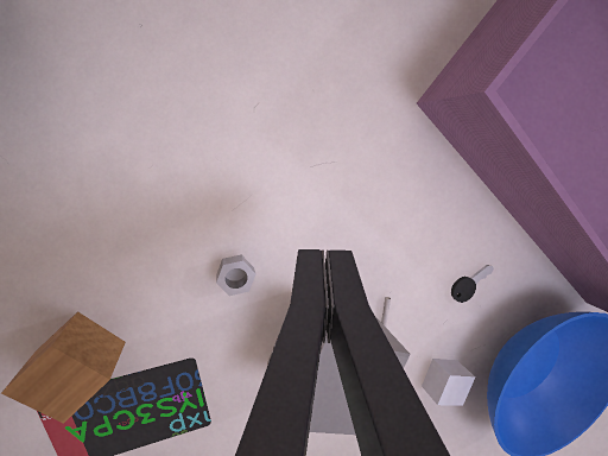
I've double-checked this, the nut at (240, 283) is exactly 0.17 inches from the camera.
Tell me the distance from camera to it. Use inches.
I think there's been a mix-up: it looks like 7.2 inches, not 0.17 inches.
